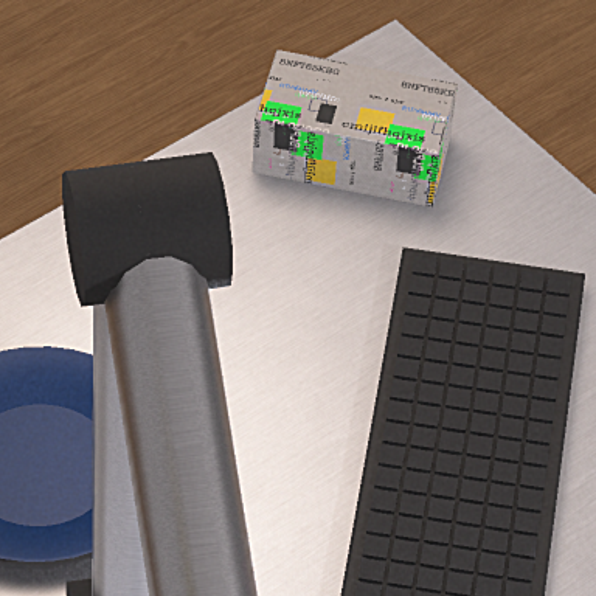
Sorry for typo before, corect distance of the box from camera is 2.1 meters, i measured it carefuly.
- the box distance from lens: 2.1 meters
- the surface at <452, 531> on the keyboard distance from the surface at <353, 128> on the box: 0.34 meters
